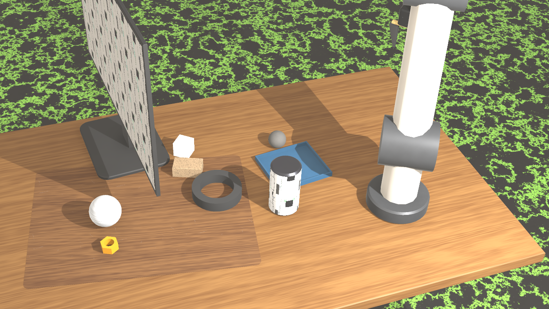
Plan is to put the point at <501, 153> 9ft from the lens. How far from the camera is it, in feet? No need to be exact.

approx. 10ft

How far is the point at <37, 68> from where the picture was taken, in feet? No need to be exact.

approx. 11ft

